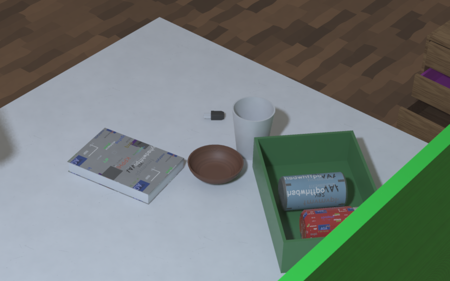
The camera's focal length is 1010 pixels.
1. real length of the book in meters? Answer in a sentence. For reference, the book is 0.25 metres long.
Along its longest axis, the book measures 0.25 metres.
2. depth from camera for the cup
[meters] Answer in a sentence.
In camera coordinates, the cup has a depth of 2.55 metres.
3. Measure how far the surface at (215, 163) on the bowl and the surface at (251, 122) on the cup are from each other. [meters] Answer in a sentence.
A string stretched from the surface at (215, 163) on the bowl to the surface at (251, 122) on the cup would measure 0.16 metres.
